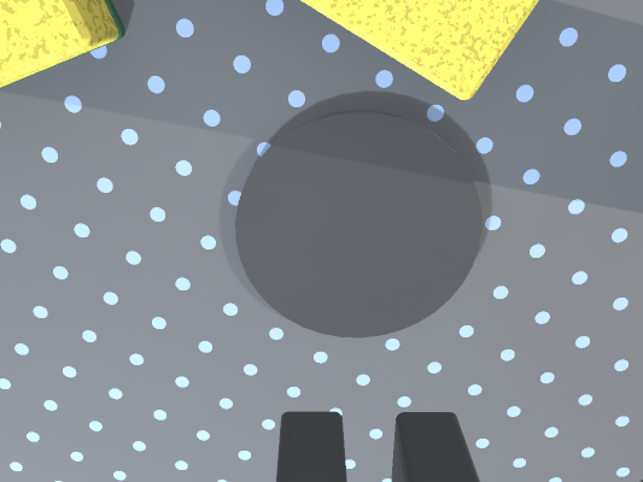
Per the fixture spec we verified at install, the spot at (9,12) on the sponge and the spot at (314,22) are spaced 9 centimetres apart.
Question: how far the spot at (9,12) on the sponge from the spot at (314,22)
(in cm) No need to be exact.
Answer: 9 centimetres

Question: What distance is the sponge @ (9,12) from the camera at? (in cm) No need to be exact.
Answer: 15 centimetres

